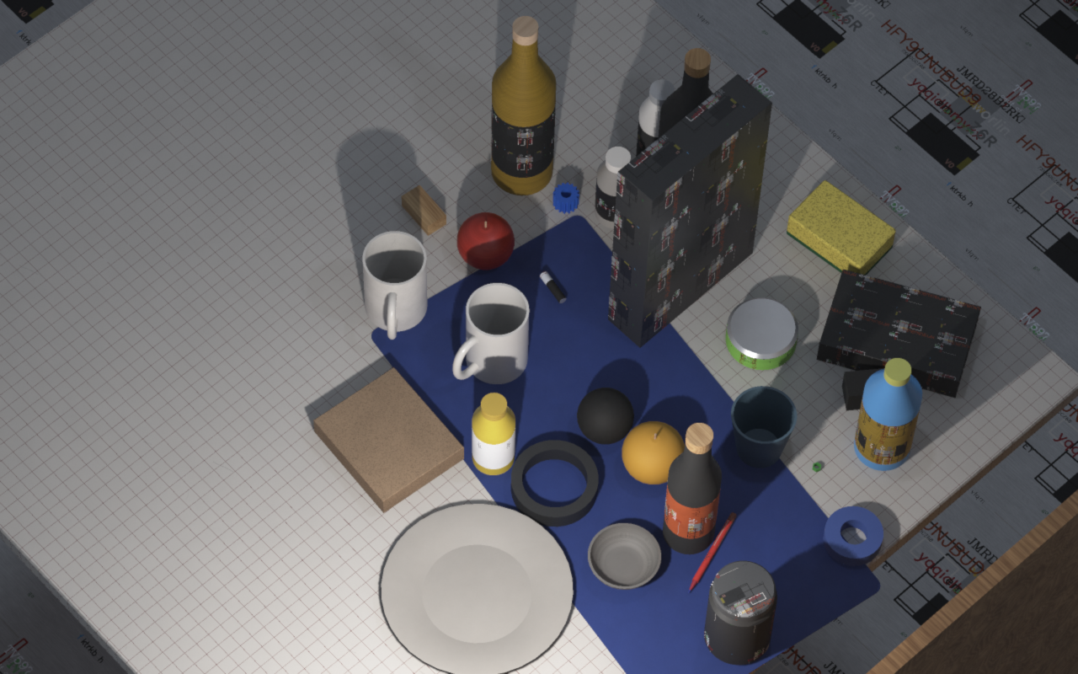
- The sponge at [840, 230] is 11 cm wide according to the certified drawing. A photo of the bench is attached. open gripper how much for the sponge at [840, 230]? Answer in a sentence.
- In reality, the sponge at [840, 230] is 11 cm wide.
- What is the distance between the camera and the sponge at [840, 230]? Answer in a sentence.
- The camera depth at the sponge at [840, 230] is 592 cm.
